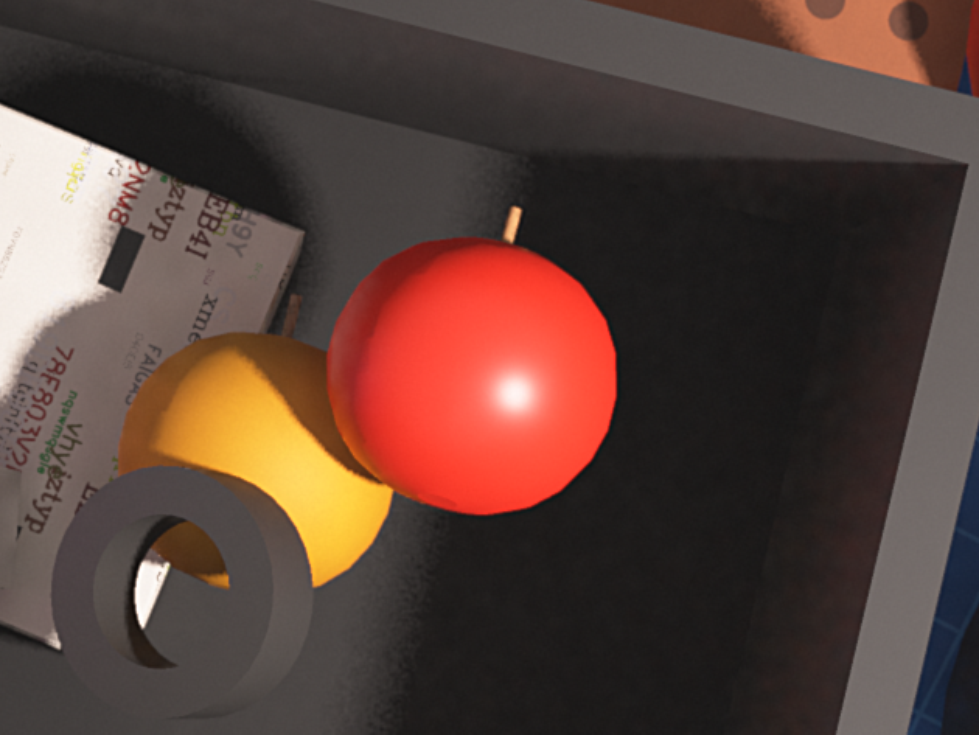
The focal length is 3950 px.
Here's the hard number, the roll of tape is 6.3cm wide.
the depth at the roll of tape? 94.6cm.
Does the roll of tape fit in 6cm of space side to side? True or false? False.
